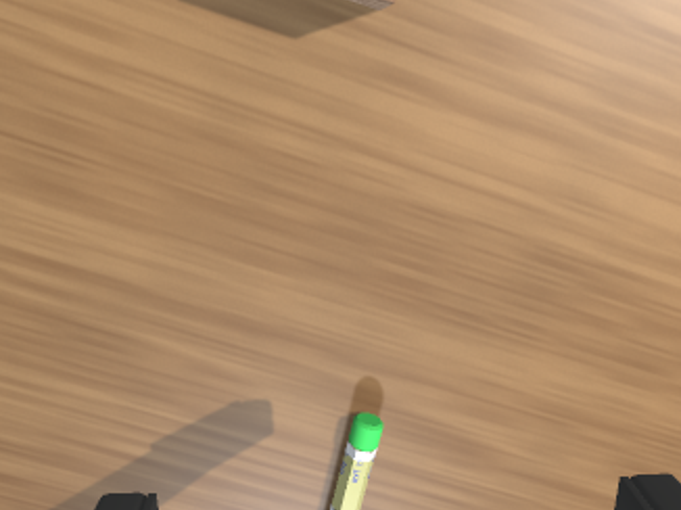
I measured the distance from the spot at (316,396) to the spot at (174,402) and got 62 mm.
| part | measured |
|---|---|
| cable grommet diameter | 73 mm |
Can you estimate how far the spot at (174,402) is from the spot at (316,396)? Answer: 62 mm.
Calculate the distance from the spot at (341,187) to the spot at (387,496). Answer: Approximately 147 mm.
